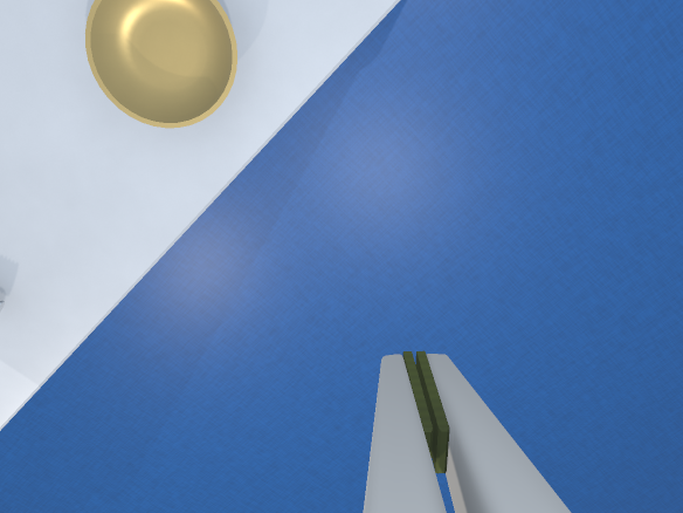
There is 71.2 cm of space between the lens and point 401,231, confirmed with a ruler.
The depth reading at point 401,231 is 71.2 cm.
